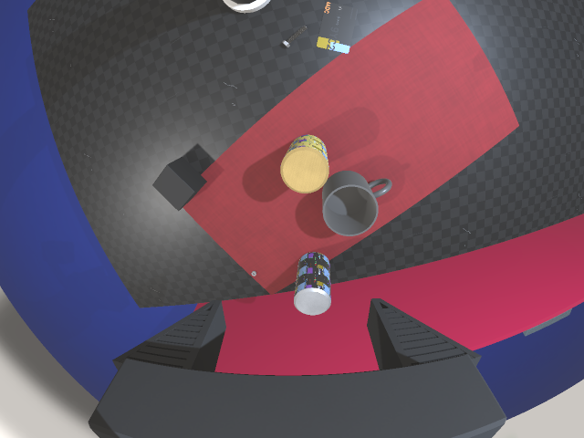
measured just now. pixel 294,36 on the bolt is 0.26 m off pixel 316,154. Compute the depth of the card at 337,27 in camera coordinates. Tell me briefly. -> It's 0.449 m away.
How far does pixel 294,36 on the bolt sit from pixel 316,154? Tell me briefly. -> It comes to 0.26 m.
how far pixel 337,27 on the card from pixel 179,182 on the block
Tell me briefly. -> It comes to 0.459 m.
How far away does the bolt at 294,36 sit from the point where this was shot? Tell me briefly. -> That's 0.457 m.
